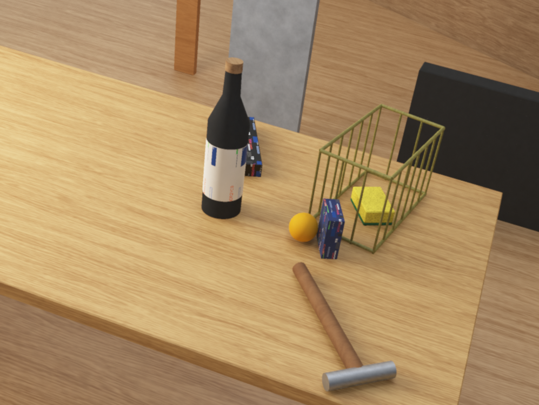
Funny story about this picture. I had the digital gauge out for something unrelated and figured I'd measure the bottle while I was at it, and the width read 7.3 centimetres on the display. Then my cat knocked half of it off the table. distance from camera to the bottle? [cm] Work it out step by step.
Actual size = 7.3 cm, as given
Endpoints: (206, 136), (247, 140)
Size in the image = √((247 - 206)² + (140 - 136)²) = 41 px
Focal length ≈ 700 px
Depth = focal length · actual size / size in the image = 700 · 7.3 / 41 = 124.6 cm
